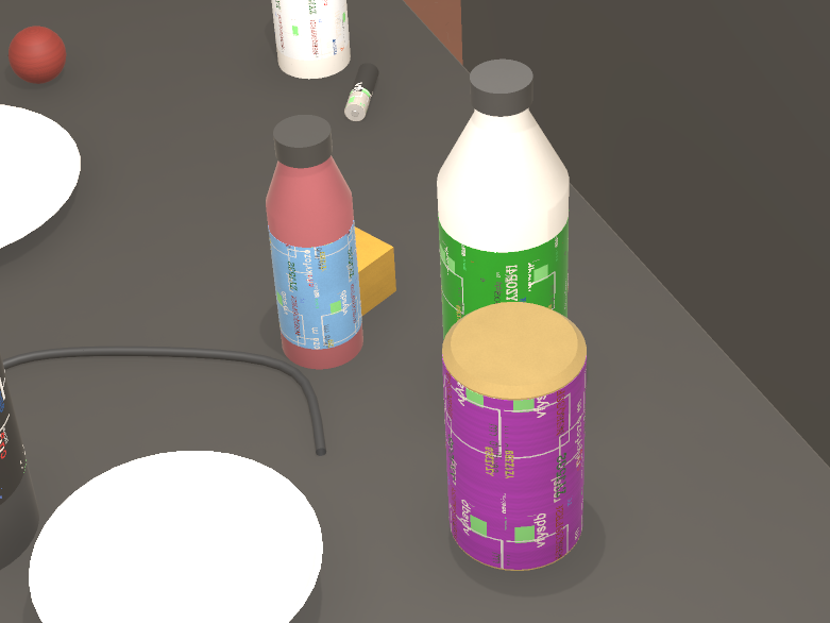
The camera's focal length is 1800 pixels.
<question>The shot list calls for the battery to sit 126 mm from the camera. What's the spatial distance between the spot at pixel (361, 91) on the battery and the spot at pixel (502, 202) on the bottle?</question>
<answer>I get 342 mm.</answer>
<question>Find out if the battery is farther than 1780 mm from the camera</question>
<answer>No.</answer>
